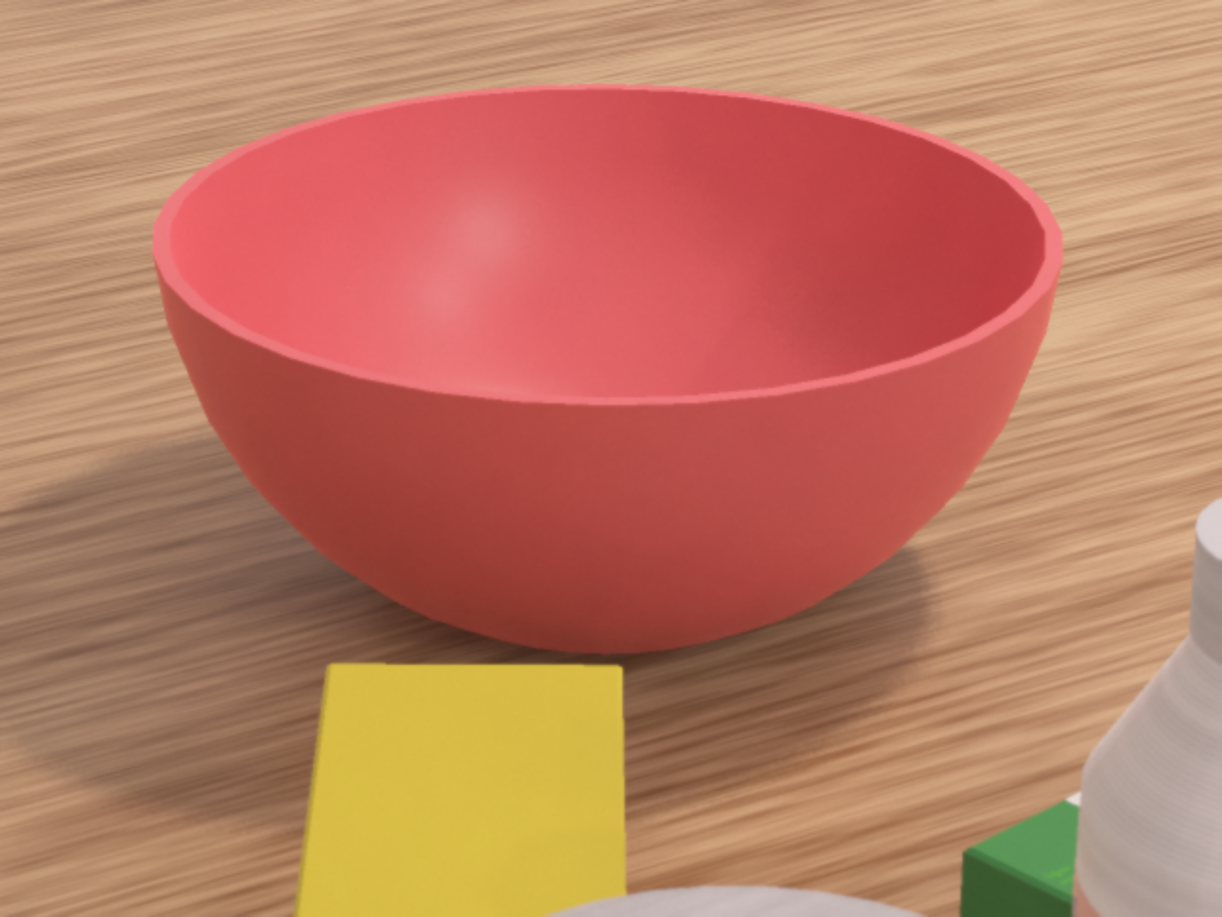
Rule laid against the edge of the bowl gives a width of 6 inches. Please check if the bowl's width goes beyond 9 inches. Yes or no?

no

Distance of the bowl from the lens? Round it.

Depth: 32 inches.

